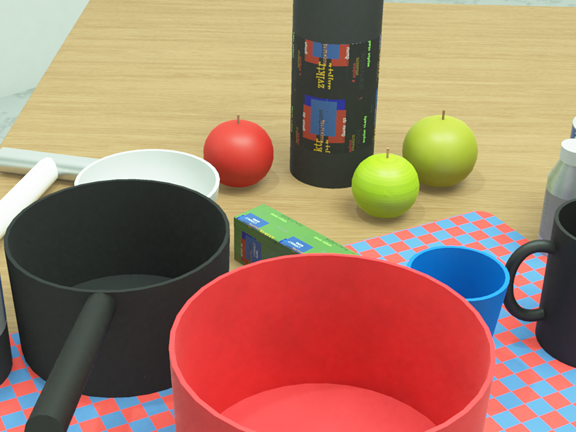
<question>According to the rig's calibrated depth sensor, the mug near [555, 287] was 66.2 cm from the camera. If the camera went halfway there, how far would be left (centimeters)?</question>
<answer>33.1 centimeters.</answer>
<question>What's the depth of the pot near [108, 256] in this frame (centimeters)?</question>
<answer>Approx. 74.2 centimeters.</answer>
